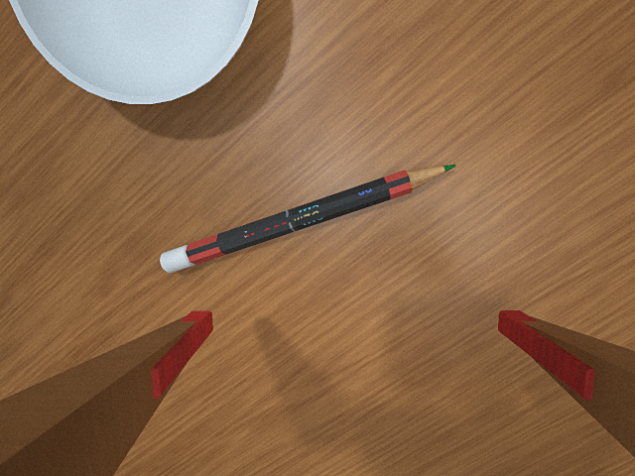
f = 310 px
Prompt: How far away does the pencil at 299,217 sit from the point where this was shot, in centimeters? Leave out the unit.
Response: 14.3

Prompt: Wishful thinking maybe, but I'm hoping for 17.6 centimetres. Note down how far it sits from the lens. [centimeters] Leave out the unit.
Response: 14.3

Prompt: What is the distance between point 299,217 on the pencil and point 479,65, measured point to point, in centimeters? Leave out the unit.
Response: 10.2

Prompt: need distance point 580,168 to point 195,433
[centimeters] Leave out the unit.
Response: 24.2

